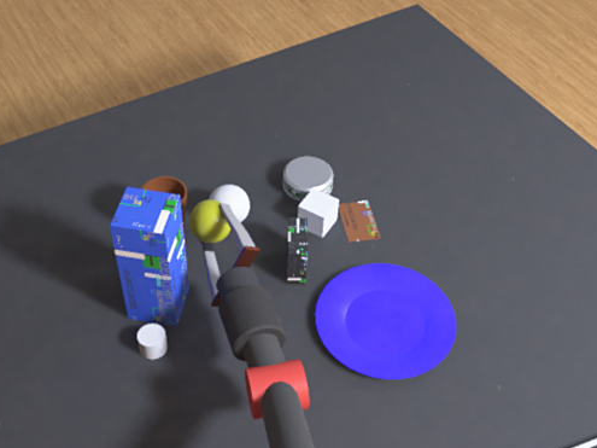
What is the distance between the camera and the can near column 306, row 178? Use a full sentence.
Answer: The camera is separated from the can near column 306, row 178 by 136.3 centimetres.
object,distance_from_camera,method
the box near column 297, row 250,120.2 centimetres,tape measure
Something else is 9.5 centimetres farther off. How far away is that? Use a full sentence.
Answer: That would be 129.7 centimetres.
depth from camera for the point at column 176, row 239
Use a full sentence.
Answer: The z-distance from the camera to the point at column 176, row 239 is 110.8 centimetres.
